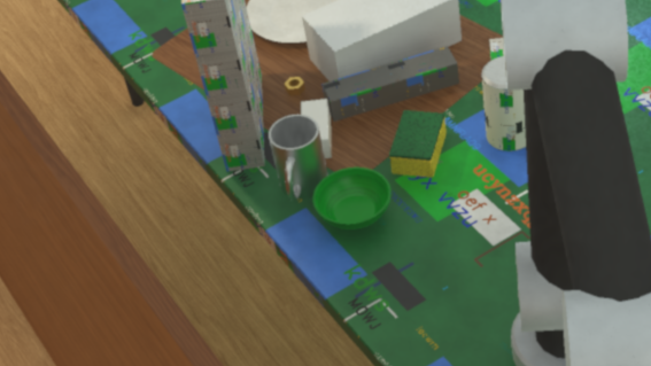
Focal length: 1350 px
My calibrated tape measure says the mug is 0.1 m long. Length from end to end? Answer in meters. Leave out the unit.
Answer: 0.1
